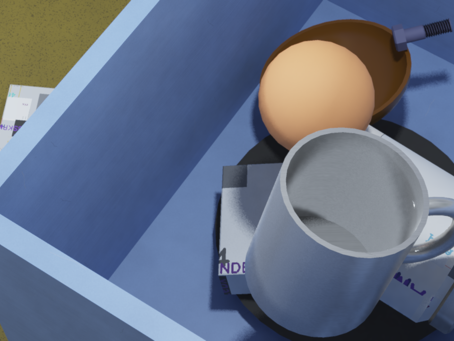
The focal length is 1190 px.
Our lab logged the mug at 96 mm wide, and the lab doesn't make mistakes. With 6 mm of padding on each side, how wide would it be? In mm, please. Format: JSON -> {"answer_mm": 108}
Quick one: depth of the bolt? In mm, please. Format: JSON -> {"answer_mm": 940}
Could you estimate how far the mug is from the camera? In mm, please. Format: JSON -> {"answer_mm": 798}
